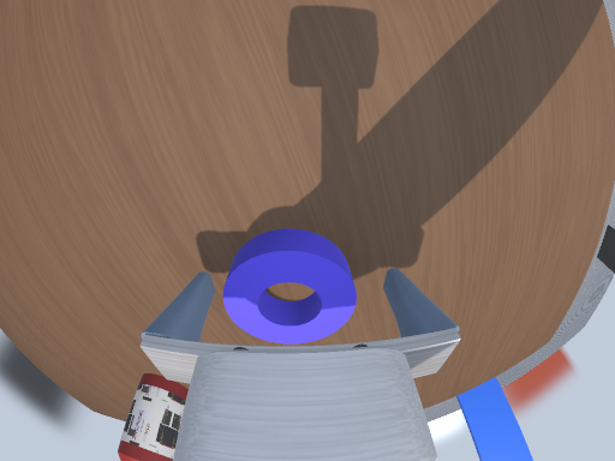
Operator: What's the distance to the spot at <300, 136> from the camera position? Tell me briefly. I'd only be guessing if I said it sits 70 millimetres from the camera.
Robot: Approximately 96 millimetres.
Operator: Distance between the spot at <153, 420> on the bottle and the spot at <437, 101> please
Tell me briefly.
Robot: Estimated: 324 millimetres.
